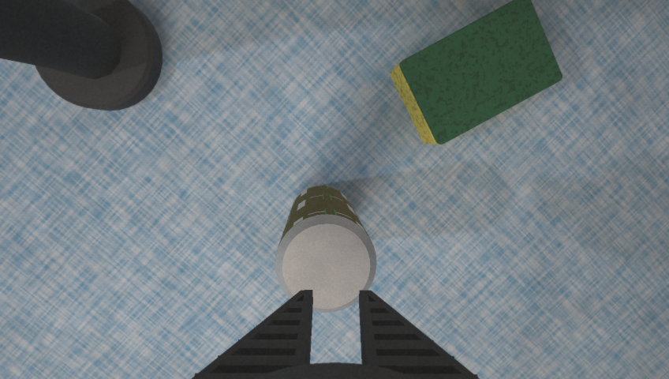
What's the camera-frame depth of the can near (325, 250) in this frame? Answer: Around 18.4cm
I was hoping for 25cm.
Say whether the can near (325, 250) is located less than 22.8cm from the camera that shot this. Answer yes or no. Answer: Yes
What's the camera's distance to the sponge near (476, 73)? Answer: Around 26.9cm
